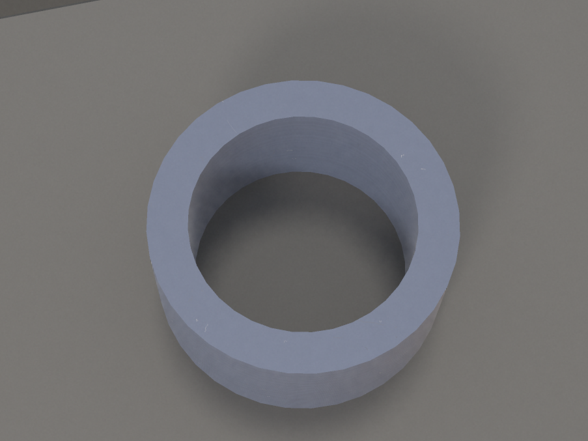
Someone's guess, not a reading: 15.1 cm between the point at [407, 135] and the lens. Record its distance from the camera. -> 46.5 cm
